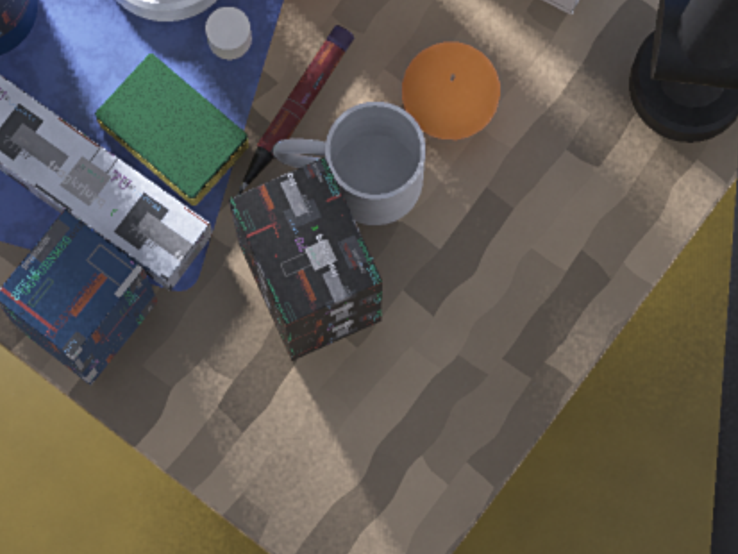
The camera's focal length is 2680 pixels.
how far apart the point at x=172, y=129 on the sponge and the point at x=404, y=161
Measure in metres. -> 0.16 m
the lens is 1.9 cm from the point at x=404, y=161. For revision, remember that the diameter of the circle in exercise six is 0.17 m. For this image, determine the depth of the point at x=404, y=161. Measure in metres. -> I think there's been a mix-up: it looks like 1.87 m, not 1.9 cm.
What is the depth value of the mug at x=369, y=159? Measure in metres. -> 1.87 m
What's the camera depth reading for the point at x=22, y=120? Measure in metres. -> 1.84 m
